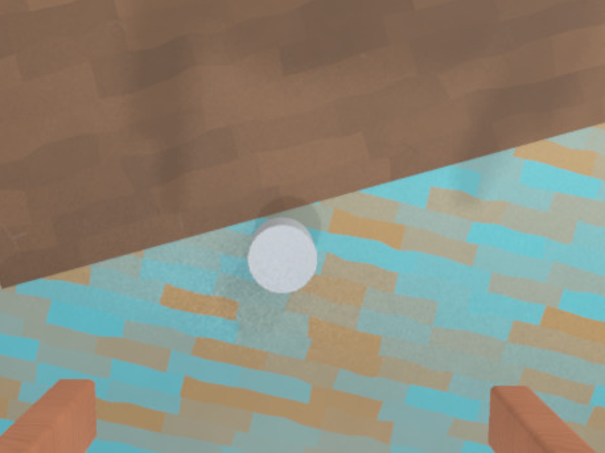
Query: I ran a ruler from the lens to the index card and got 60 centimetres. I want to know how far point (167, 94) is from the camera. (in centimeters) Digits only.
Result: 25.3
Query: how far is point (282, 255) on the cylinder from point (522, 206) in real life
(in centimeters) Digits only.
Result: 11.9
